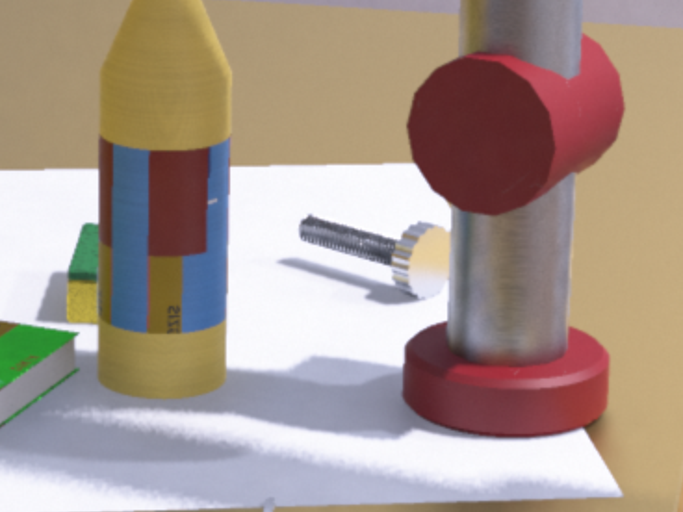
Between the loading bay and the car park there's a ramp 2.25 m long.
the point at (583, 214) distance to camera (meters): 2.37
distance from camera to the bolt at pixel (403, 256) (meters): 2.17
